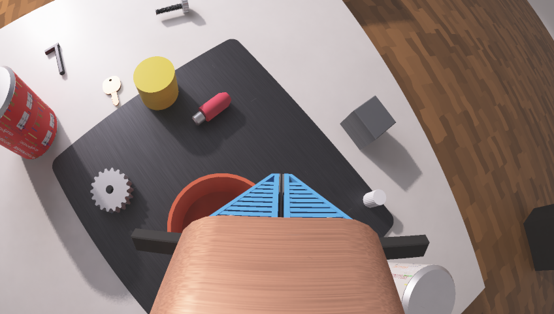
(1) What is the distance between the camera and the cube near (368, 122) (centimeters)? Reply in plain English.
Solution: In camera coordinates, the cube near (368, 122) has a depth of 32.6 cm.
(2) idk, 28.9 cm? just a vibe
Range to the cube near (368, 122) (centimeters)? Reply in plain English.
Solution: The cube near (368, 122) sits 32.6 cm from the camera.
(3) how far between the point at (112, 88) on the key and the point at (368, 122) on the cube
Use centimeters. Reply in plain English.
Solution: Taking depth into account, the point at (112, 88) on the key and the point at (368, 122) on the cube are 32.1 cm apart.
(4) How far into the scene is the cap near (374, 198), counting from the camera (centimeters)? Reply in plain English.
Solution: Seen from the camera, the cap near (374, 198) lies at a depth of 31.8 cm.
